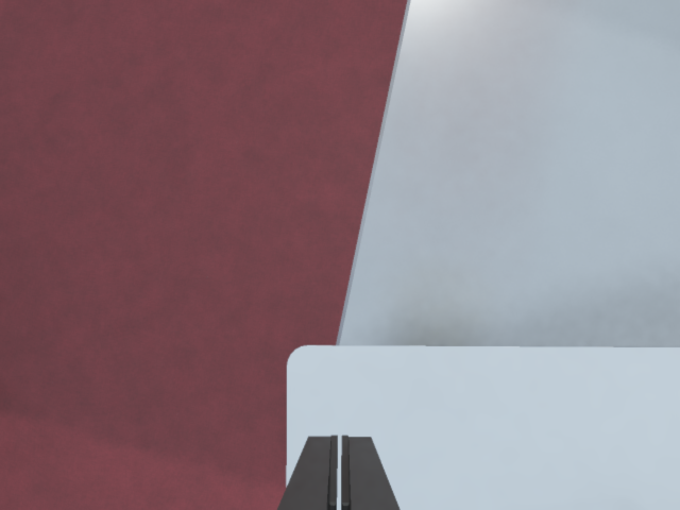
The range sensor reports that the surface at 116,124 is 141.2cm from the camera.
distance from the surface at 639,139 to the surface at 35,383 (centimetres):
143
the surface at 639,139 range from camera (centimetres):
28.9
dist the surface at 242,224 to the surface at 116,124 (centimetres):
39.3
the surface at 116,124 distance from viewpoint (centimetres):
141.2
